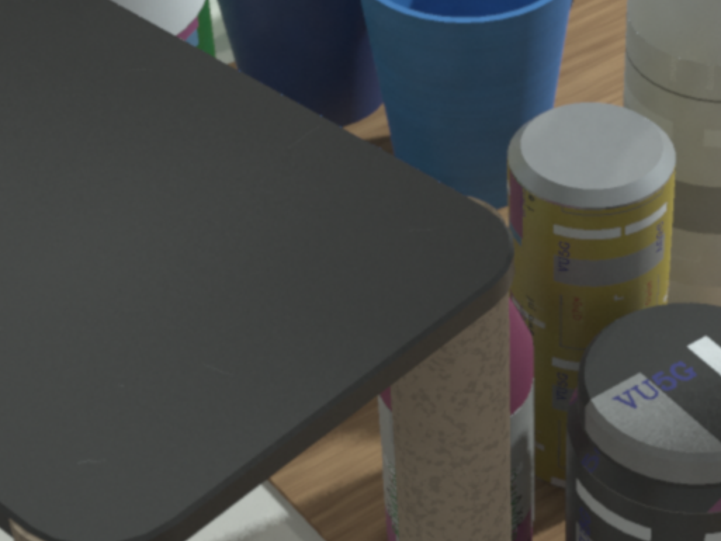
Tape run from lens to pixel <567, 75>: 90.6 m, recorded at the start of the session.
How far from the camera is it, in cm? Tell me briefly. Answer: About 90.6cm, going by the photo. Is 90.6 m a typo?
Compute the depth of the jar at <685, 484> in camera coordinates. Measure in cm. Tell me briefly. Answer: Approximately 60.1cm.
